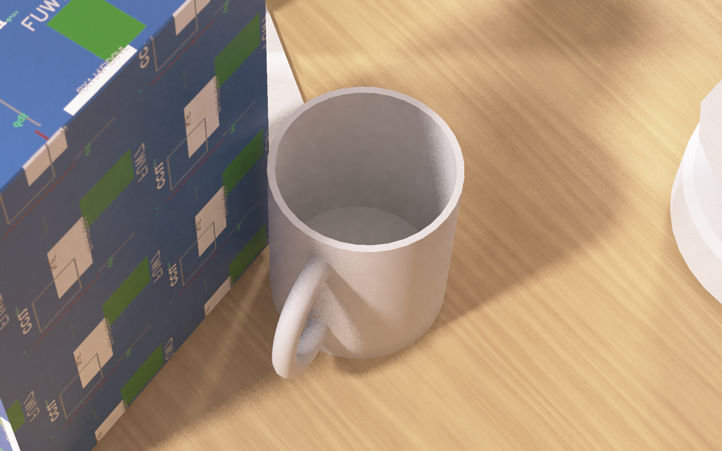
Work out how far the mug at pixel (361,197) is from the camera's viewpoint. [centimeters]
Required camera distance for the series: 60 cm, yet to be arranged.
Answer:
71.9
